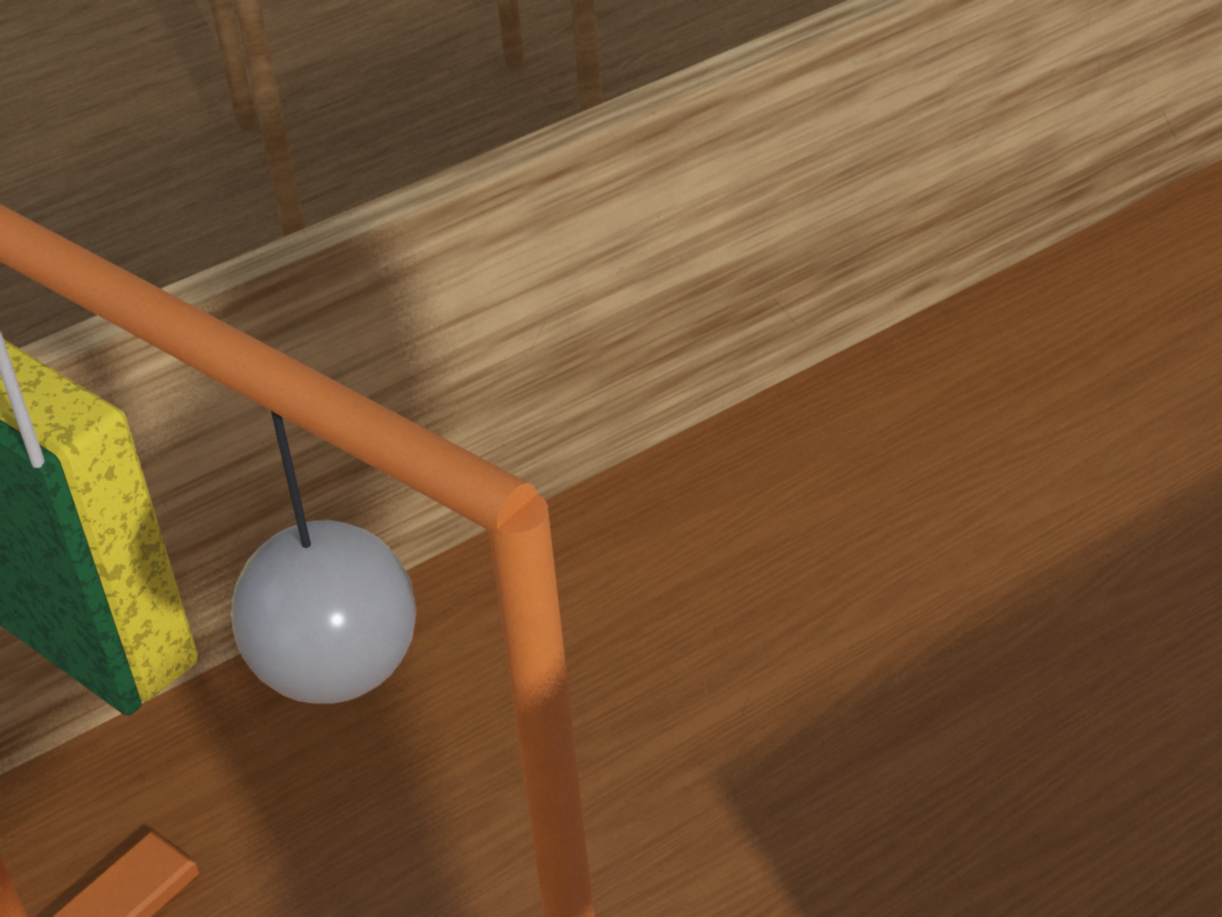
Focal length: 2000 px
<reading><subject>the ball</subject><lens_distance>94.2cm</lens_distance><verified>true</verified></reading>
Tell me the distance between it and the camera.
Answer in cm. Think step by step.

Distance = 94.2 cm (given)
Answer: 94.2 cm
